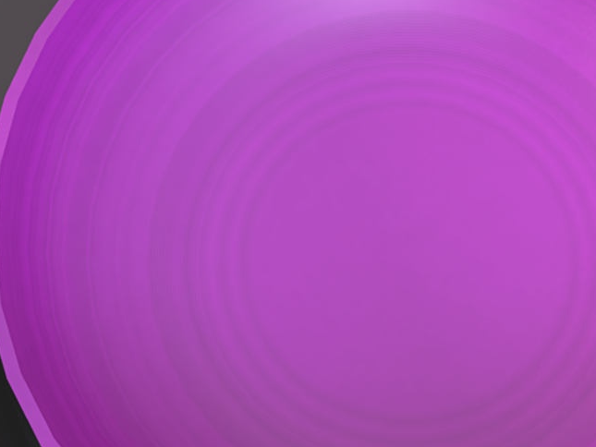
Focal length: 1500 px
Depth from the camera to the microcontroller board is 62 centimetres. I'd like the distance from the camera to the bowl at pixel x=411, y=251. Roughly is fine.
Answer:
36 centimetres
